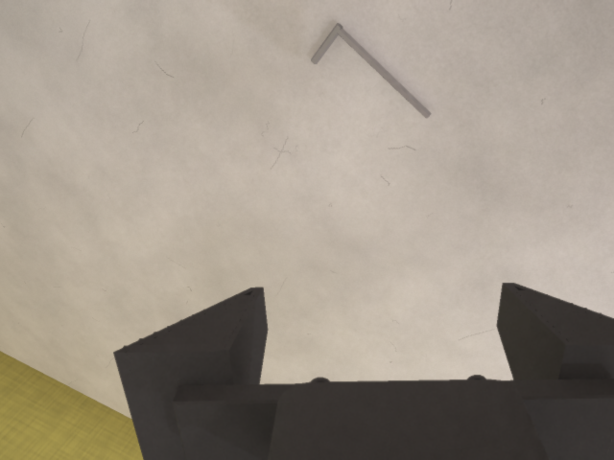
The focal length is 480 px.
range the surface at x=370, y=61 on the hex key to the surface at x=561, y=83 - 8.2 cm
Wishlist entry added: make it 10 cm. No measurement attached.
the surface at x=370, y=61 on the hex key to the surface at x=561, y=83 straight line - 8.2 cm
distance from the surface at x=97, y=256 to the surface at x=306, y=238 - 19.2 cm
